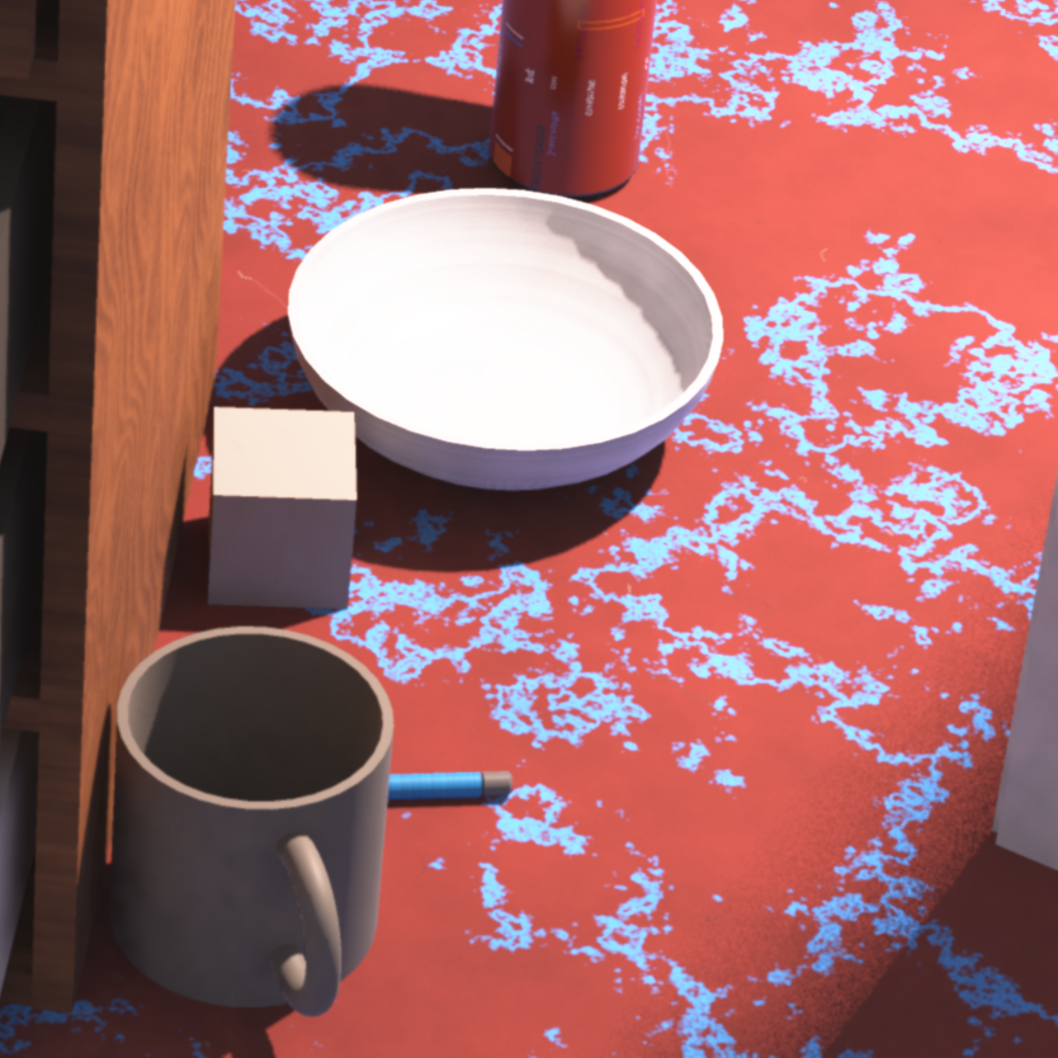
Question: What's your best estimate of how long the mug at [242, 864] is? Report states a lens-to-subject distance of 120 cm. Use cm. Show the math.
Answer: Distance from the camera ≈ 120.0 cm (as stated)
Opposite edges: (231, 1006), (263, 627)
Size in pixels = √((263 - 231)² + (1006 - 627)²) = 380 px
Focal length ≈ 5220 px
True size = distance from the camera × size in pixels / focal length = 120.0 × 380 / 5220 = 8.7 cm
